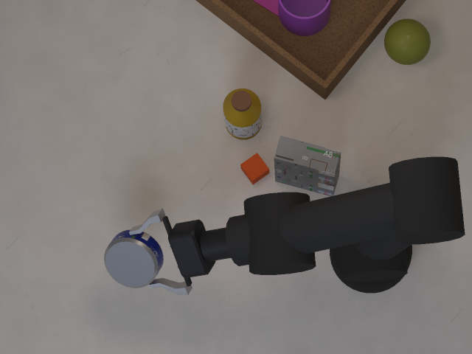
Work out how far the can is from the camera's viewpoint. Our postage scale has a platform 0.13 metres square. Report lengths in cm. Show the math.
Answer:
Actual size ≈ 8.3 cm
Edges: (110, 242), (156, 274)
Size in the image = √((156 − 110)² + (274 − 242)²) = 56 px
Focal length ≈ 2460 px
Distance from the camera = focal length × actual size ÷ size in the image = 2460 × 8.3 ÷ 56 = 364.6 cm
